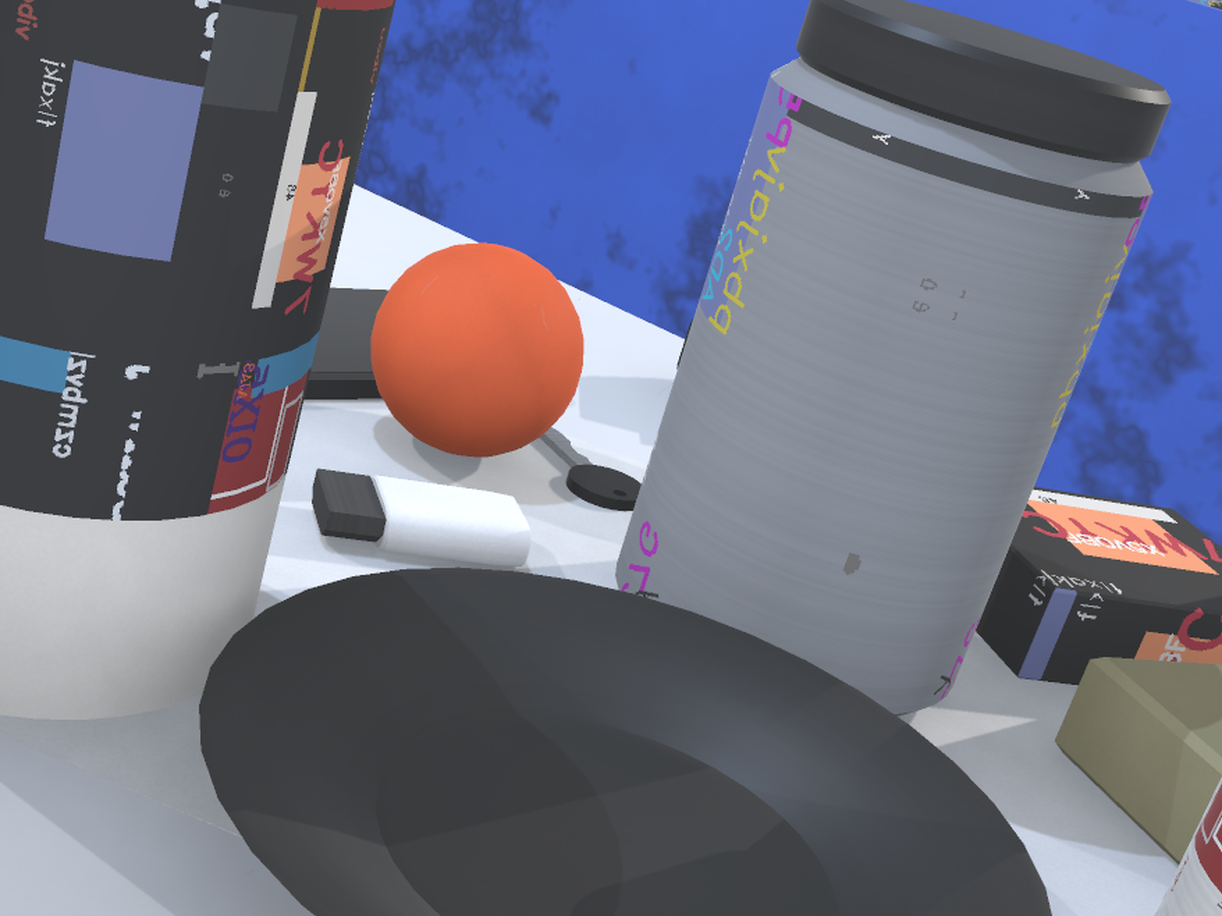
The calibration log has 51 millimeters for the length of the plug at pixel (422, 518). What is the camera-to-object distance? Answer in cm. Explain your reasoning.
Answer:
Physical span = 5.1 cm (from the question)
Edge pixels: (312, 504), (529, 532)
Span in pixels = sqrt((529 - 312)**2 + (532 - 504)**2) = 219 px
Focal length ~ 1750 px
Depth = focal length * physical span / span in pixels = 1750 * 5.1 / 219 = 40.8 cm
